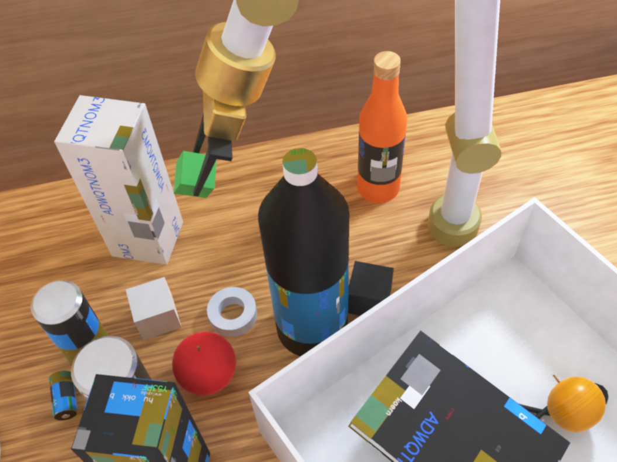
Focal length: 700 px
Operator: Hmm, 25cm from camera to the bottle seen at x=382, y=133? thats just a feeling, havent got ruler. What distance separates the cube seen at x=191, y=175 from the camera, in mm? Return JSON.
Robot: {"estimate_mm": 770}
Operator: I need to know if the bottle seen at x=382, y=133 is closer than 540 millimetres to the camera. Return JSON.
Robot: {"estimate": false}
